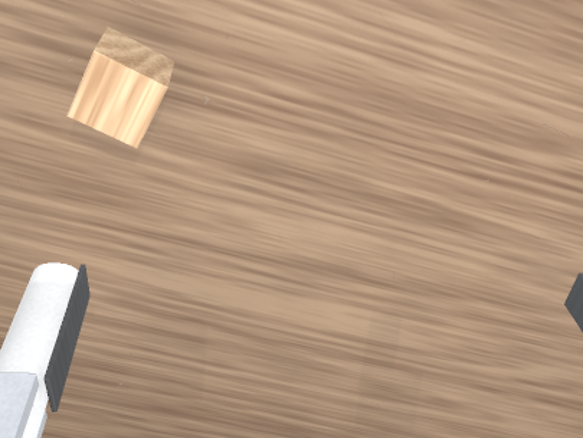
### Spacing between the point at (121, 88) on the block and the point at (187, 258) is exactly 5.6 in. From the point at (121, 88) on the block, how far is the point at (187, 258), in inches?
5.6 in

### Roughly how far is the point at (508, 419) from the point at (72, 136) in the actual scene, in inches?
Approx. 16.2 in

